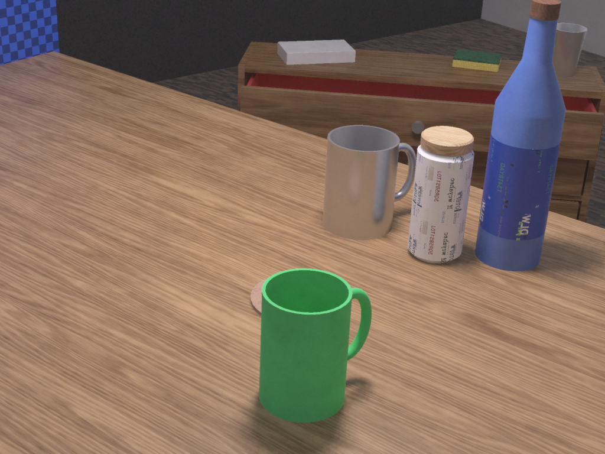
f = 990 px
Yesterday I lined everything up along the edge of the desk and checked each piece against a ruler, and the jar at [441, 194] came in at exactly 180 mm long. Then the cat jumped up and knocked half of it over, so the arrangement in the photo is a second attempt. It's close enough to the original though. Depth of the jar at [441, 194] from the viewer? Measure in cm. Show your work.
Physical span = 18.0 cm (given)
Endpoints: (432, 262), (449, 126)
Span in the image = sqrt((449 - 432)**2 + (262 - 126)**2) = 137 px
Depth = focal length * physical span / span in the image = 990 * 18.0 / 137 = 130.1 cm
